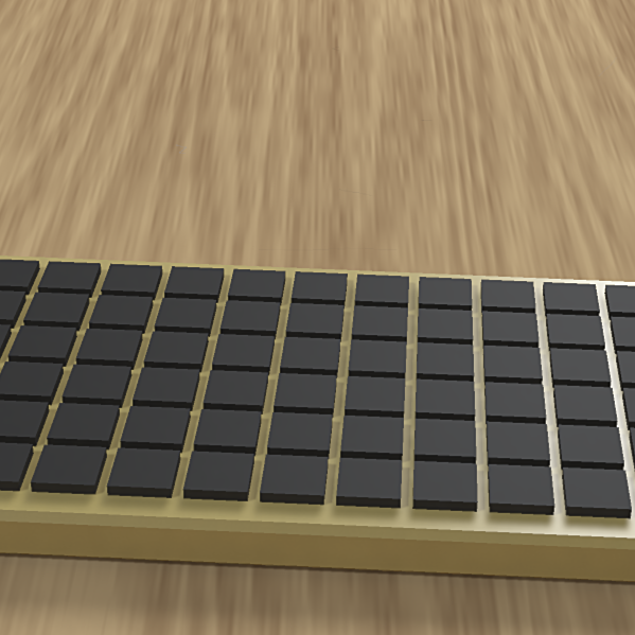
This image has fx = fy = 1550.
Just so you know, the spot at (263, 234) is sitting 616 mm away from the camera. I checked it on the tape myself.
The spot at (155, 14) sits 822 mm from the camera.
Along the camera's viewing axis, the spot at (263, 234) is 616 mm out.
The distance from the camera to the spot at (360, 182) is 656 mm.
